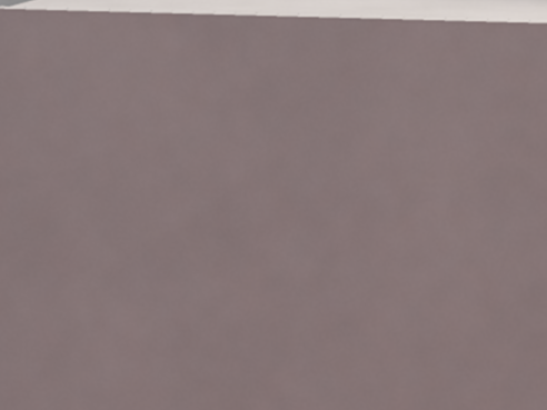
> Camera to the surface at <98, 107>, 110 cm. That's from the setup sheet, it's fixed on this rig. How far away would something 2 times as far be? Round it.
220 cm
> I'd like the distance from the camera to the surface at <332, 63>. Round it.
109 cm
